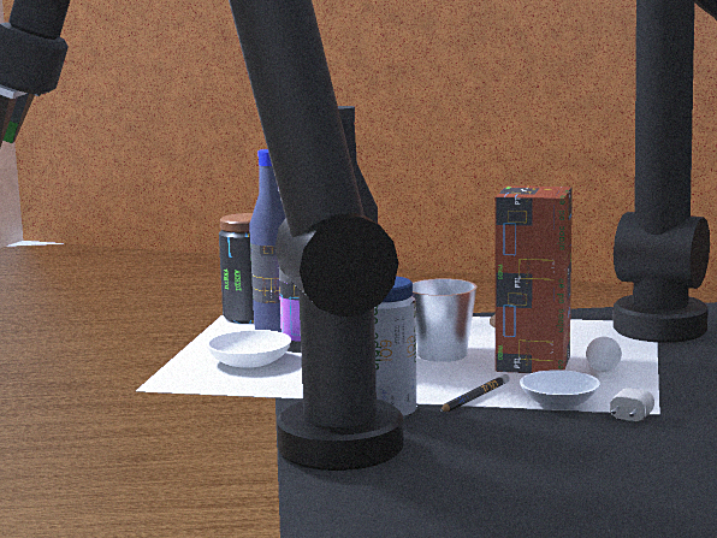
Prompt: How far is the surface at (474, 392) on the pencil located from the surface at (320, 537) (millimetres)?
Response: 372 mm.

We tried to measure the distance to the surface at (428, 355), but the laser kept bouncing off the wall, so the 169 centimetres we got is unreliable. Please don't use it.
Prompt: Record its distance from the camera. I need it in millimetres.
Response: 1566 mm.

